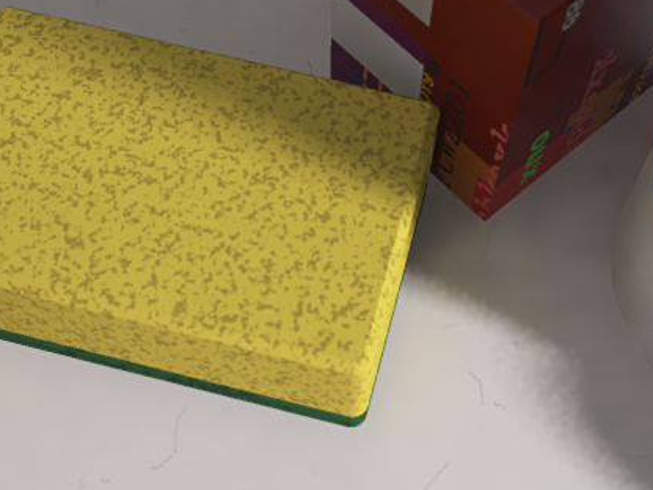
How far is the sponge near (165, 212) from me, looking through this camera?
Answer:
around 8.6 inches
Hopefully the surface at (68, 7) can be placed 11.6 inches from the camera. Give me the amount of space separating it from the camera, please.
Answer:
around 11.5 inches
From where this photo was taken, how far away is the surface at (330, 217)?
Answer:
around 8.6 inches
